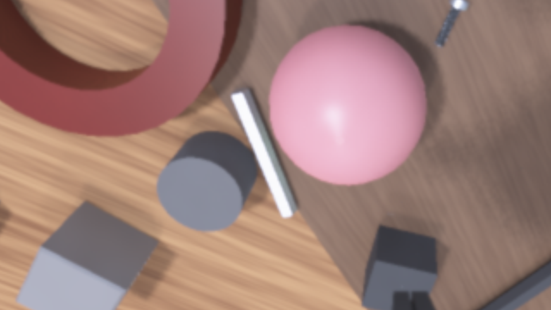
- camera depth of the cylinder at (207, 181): 23 cm
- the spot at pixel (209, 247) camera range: 28 cm
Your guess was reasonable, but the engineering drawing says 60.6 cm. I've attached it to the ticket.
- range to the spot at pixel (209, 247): 60.6 cm
